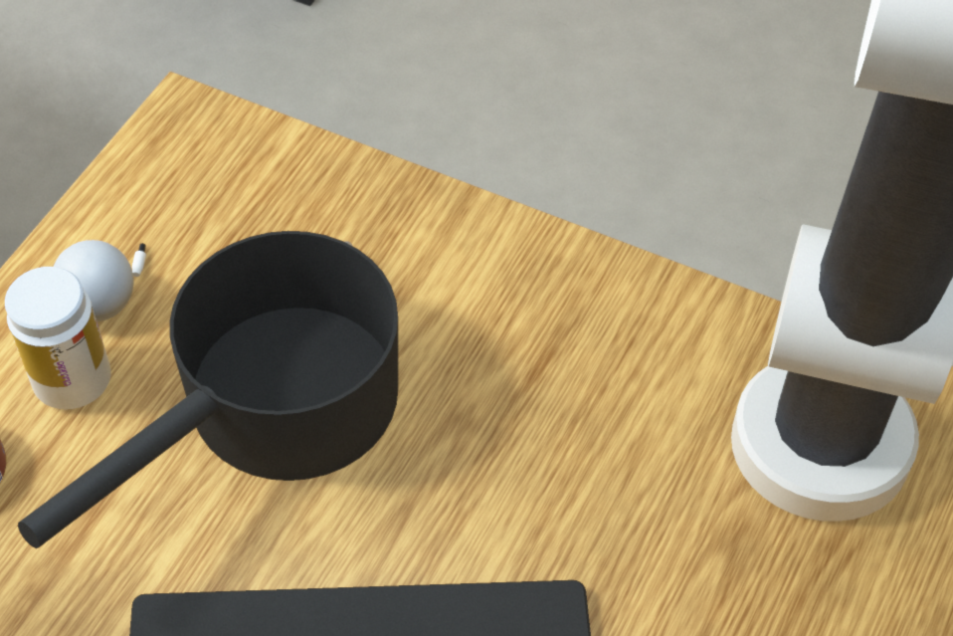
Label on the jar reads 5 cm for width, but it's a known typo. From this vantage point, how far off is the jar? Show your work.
Real span ~ 6.1 cm
Endpoints: (18, 351), (96, 325)
Apparent span = sqrt((96 - 18)**2 + (351 - 325)**2) = 82 px
Focal length ~ 1570 px
Distance = focal length * real span / apparent span = 1570 * 6.1 / 82 = 116.8 cm
